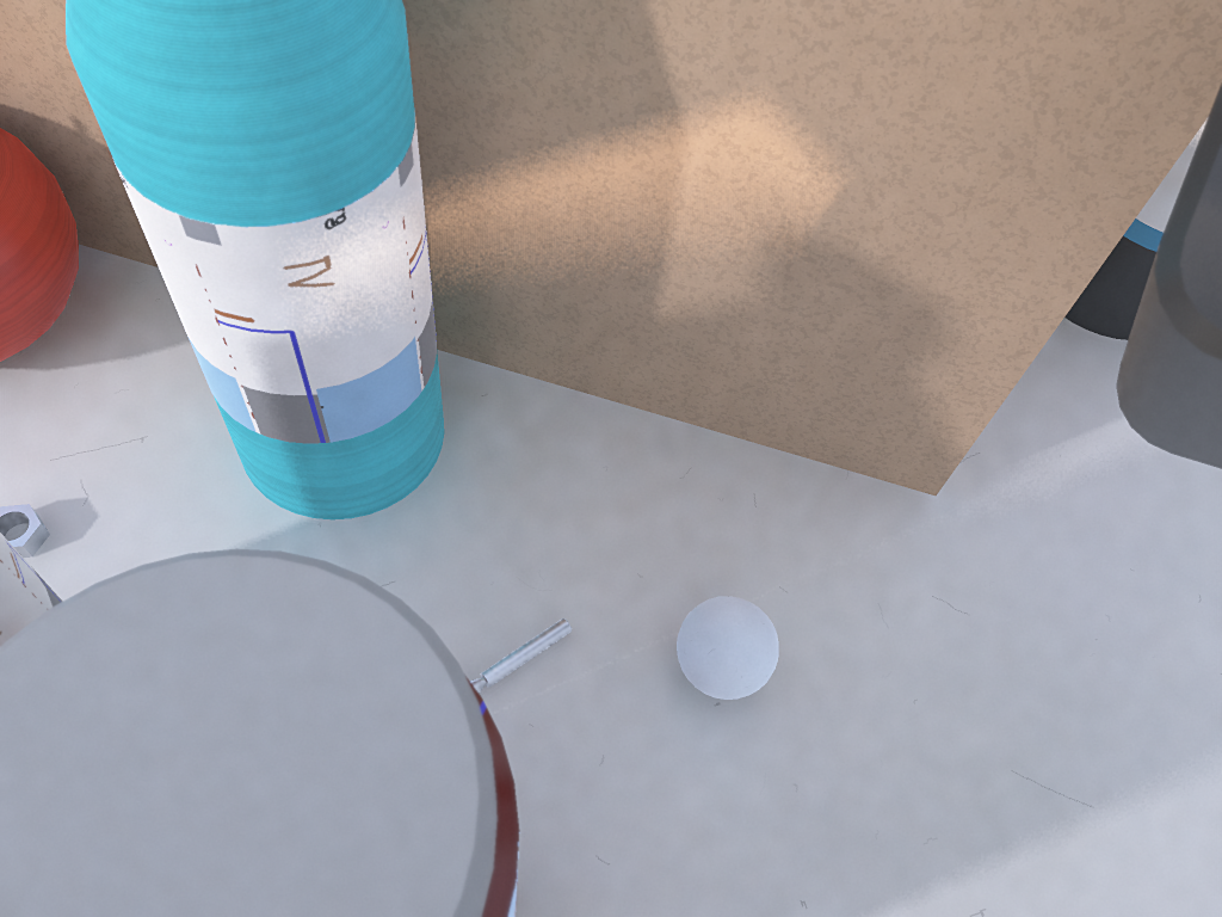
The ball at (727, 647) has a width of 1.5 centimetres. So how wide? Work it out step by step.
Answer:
Actual size = 1.5 cm (your figure)
So the width is 1.5 cm.
